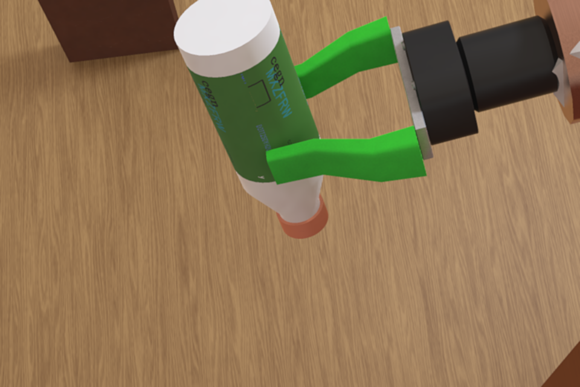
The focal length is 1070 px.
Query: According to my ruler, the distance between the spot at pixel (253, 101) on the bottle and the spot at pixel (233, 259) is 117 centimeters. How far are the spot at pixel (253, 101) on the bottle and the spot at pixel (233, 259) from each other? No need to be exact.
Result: 117 centimeters.
